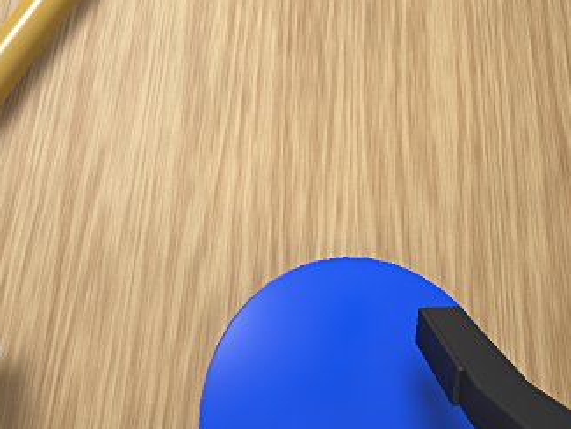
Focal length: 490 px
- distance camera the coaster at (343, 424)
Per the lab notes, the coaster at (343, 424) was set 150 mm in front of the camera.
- 150 mm
